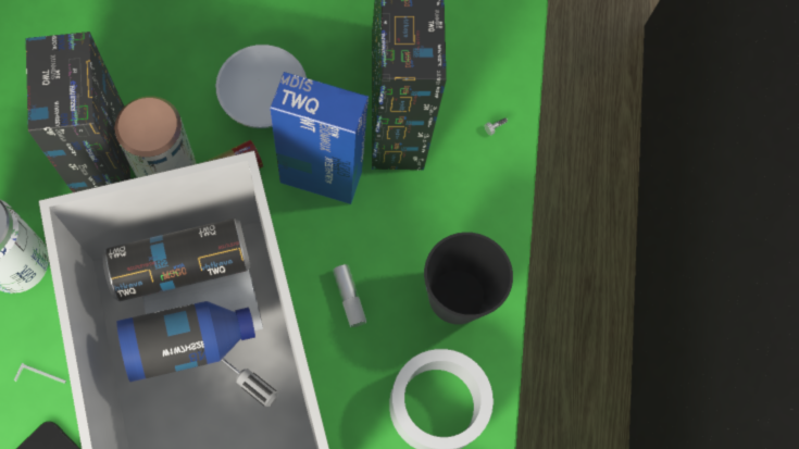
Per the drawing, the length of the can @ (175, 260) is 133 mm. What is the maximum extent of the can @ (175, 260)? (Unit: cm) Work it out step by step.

Physical size = 13.3 cm, as given
There's nothing to calculate: the length is 13.3 cm.
